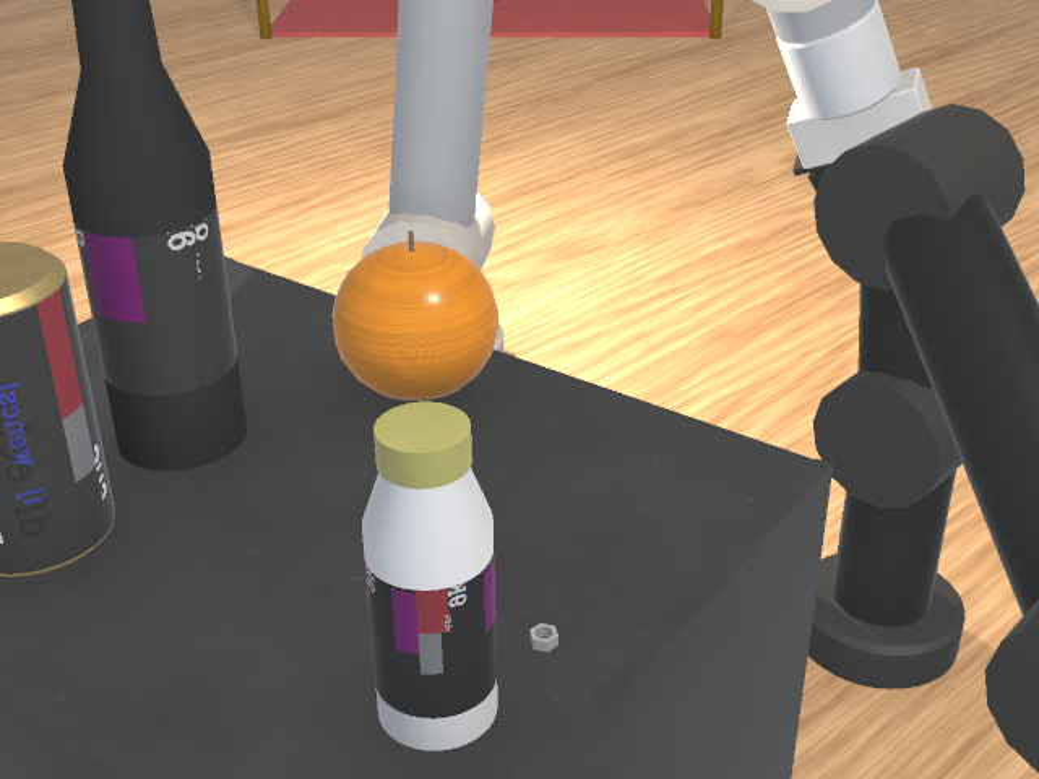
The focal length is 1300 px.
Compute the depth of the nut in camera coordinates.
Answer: About 0.492 m.
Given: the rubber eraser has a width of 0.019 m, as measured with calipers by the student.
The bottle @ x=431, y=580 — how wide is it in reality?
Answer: About 0.041 m.
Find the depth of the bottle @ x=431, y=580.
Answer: About 0.407 m.
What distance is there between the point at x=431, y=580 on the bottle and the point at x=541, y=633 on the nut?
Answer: About 0.098 m.
